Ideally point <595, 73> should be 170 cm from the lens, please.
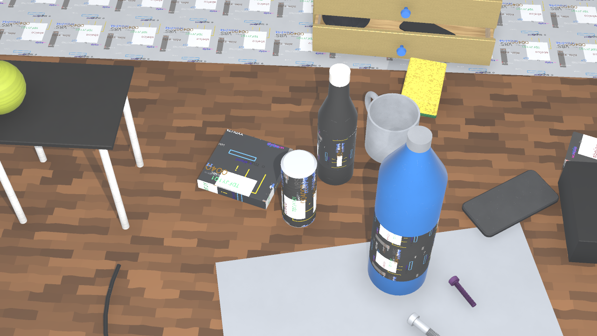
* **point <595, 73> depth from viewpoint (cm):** 239
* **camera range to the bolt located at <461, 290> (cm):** 122
